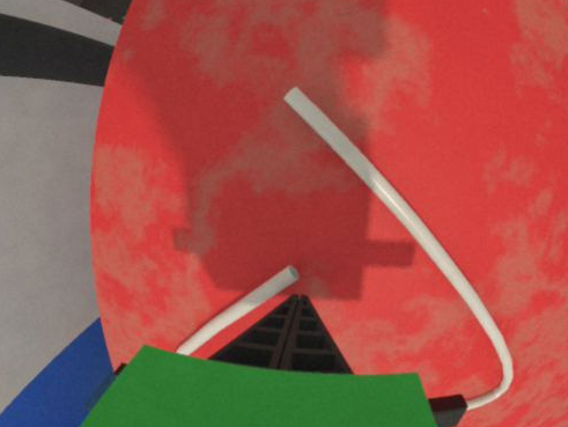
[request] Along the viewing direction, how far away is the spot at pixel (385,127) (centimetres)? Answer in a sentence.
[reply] Seen from the camera, the spot at pixel (385,127) lies at a depth of 9.5 centimetres.
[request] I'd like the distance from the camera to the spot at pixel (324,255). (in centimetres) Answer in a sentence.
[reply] The range from the camera to the spot at pixel (324,255) is 11.2 centimetres.
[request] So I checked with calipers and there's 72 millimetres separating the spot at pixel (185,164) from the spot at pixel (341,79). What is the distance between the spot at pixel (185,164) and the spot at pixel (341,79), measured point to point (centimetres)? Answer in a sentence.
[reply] Between the spot at pixel (185,164) and the spot at pixel (341,79), the distance is 7.2 centimetres.
